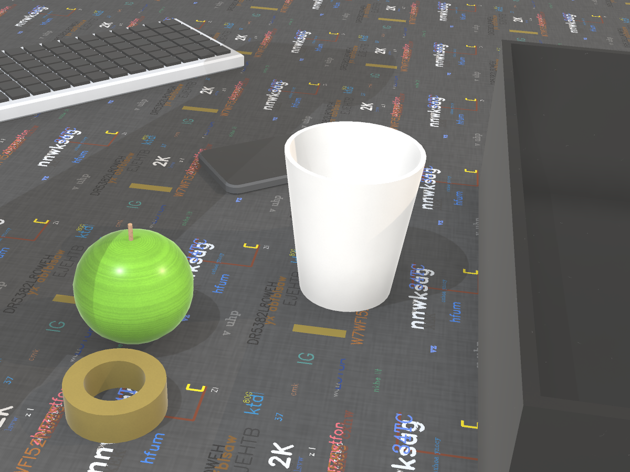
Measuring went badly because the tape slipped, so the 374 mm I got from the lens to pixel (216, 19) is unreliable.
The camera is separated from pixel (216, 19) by 1046 mm.
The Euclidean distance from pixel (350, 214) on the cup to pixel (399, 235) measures 43 mm.
